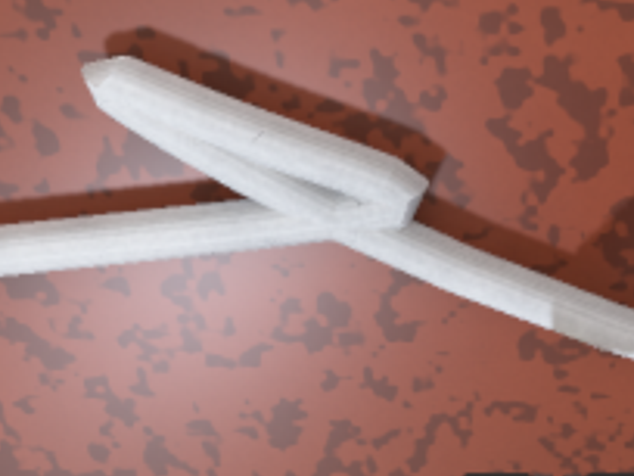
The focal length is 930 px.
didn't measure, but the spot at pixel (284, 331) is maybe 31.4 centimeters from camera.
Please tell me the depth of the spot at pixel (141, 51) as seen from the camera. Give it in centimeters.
Its depth is about 12 cm.
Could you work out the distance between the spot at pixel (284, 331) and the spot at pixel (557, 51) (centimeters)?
approx 5.6 cm
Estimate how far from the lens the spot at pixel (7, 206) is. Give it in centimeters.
Looks like 13.6 cm.
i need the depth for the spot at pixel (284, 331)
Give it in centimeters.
About 13.7 cm.
